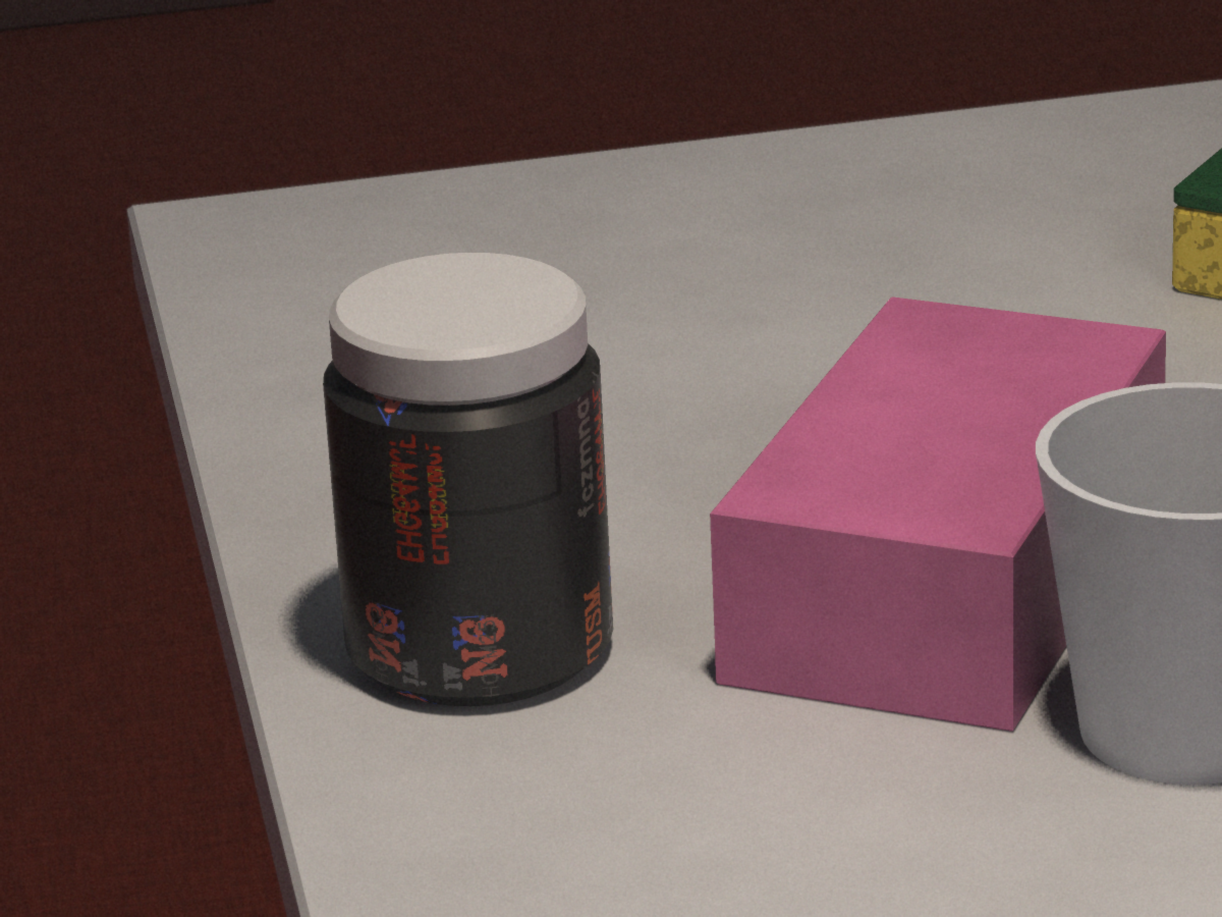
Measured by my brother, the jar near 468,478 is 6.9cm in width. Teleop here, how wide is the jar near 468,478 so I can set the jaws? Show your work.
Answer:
Physical size = 6.9 cm (given)
No estimate is needed, so the answer is 6.9 cm.
